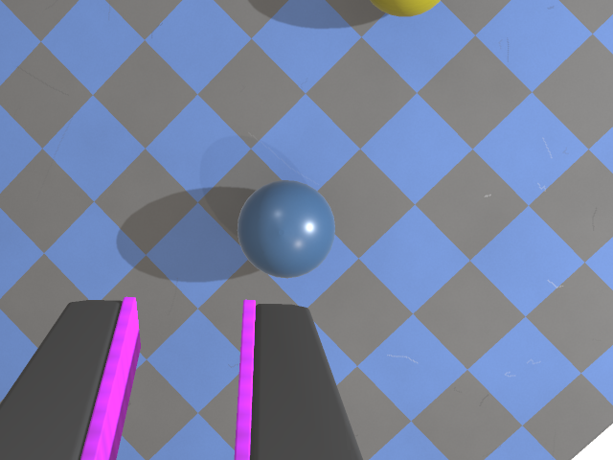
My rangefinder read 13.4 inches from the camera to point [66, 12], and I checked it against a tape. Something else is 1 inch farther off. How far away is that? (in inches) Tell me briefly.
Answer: That comes to 14.4 inches.
